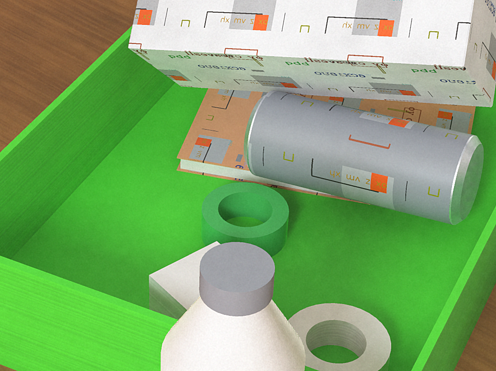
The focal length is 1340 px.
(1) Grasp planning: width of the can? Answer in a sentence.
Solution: My estimate is 52 mm.
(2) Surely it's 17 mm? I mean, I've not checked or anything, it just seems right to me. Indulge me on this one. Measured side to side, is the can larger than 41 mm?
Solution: yes
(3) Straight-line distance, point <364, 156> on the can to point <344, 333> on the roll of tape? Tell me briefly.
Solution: 107 mm
